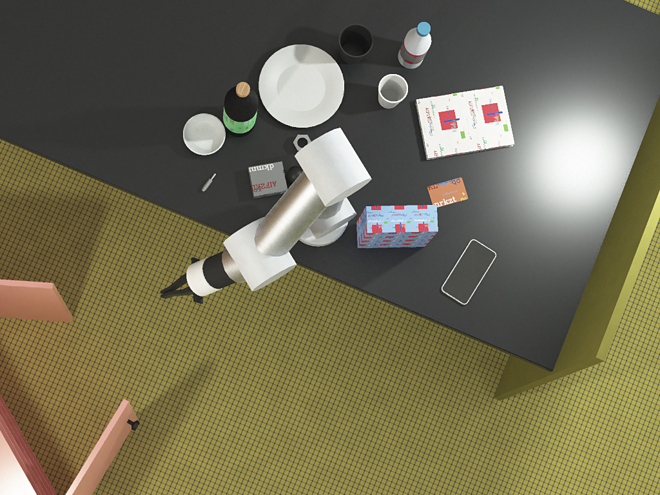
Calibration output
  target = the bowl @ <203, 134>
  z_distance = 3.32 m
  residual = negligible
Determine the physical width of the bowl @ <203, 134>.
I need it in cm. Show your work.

Distance = 332.0 cm (as stated)
Endpoints: (183, 134), (225, 134)
Size in the image = 225 - 183 = 42 px
Focal length ≈ 1650 px
True size = distance × size in the image / focal length = 332.0 × 42 / 1650 = 8.5 cm
